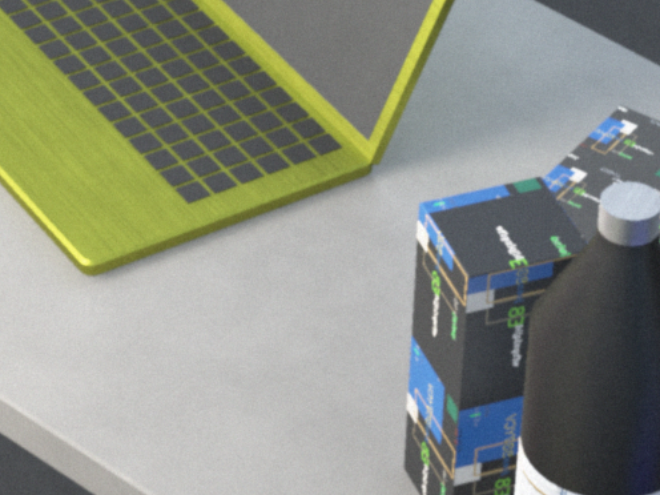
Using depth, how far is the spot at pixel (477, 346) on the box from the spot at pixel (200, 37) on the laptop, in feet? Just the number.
1.6
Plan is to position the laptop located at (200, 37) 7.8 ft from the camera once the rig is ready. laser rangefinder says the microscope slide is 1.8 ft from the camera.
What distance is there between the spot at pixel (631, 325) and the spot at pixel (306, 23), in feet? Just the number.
2
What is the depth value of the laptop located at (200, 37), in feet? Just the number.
8.2
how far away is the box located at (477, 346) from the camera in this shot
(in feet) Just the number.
6.7
